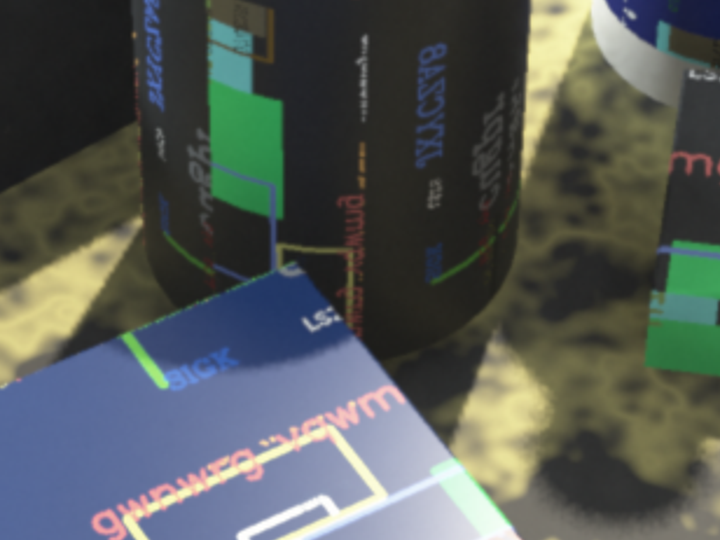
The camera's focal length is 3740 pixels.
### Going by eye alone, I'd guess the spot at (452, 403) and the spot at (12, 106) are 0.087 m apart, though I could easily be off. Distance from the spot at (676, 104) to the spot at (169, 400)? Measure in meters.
0.193

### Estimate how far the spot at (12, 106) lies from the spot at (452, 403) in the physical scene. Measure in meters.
0.115

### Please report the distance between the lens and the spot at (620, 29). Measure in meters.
0.834

